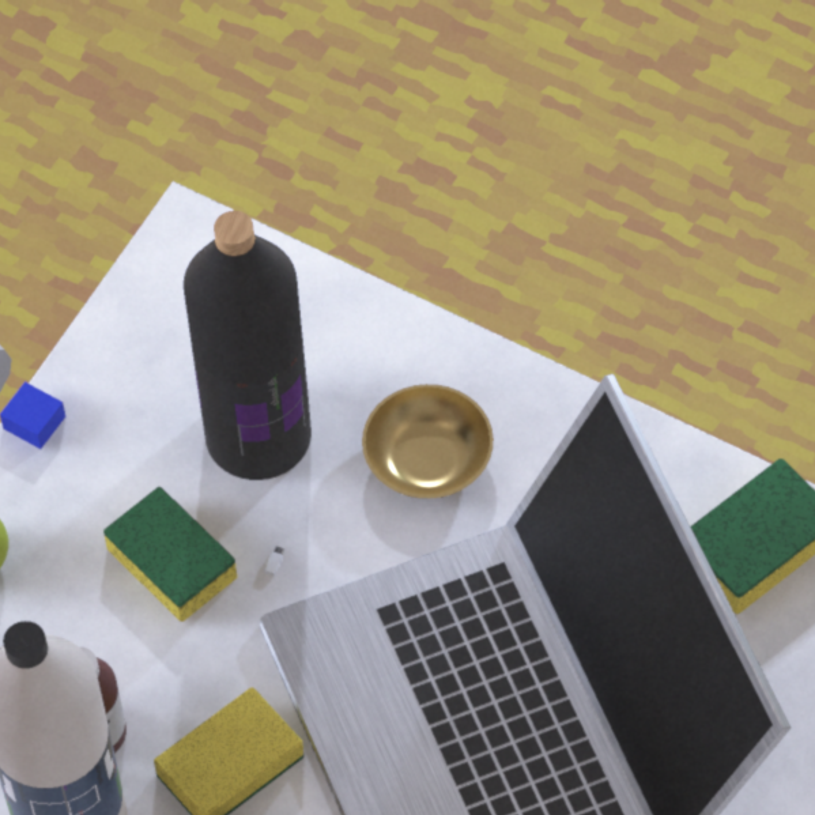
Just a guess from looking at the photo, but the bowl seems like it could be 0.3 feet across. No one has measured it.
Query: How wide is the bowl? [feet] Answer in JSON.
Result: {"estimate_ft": 0.4}
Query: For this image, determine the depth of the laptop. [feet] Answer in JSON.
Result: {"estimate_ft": 9.4}
